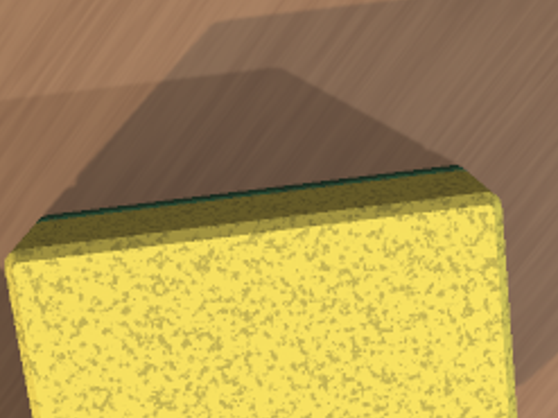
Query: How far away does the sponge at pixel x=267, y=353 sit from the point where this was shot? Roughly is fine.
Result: 21 centimetres
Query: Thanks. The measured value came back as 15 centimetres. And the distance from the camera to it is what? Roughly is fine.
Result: 15 centimetres
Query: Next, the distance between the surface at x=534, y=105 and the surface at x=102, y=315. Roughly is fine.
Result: 7 centimetres
